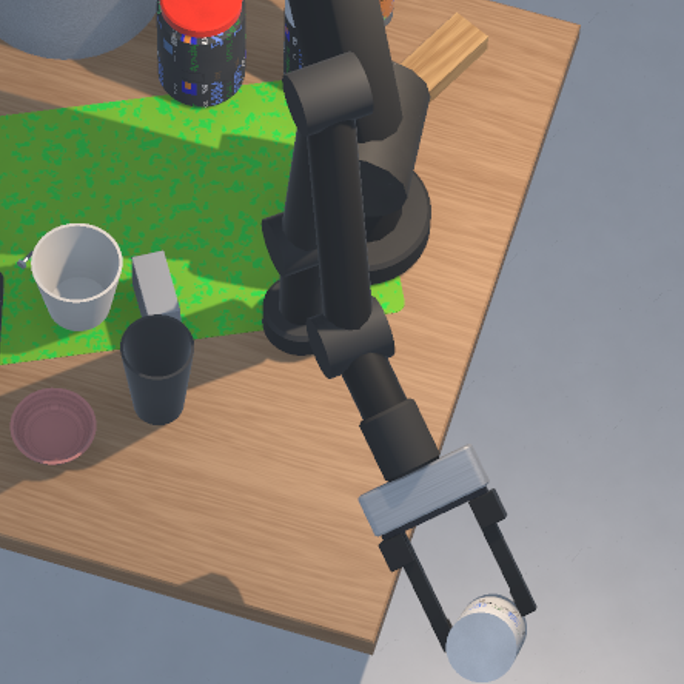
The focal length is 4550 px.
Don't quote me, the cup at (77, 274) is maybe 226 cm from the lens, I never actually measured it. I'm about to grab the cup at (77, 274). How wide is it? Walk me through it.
Depth ≈ 422.2 cm
Edges: (31, 263), (116, 287)
Apparent size = √((116 − 31)² + (287 − 263)²) = 88 px
Physical size = depth × apparent size / focal length = 422.2 × 88 / 4550 = 8.2 cm
